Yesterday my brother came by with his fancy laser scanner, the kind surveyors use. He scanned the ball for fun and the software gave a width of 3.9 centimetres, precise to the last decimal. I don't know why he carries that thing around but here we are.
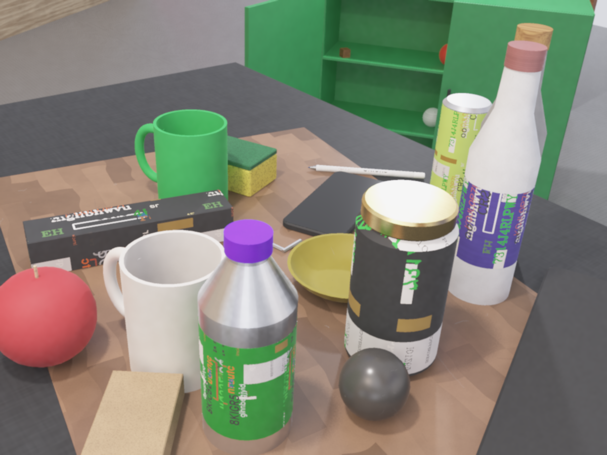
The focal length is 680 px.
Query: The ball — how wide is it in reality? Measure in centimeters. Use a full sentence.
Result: The width across the ball works out to 3.9 centimetres.
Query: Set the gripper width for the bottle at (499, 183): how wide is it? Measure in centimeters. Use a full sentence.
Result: In reality, the bottle at (499, 183) is 4.5 centimetres wide.
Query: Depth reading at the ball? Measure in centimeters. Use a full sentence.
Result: The ball has a depth from the camera of 36.3 centimetres.
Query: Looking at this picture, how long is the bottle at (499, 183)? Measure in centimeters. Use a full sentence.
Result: The overall length of the bottle at (499, 183) works out to 18.3 centimetres.
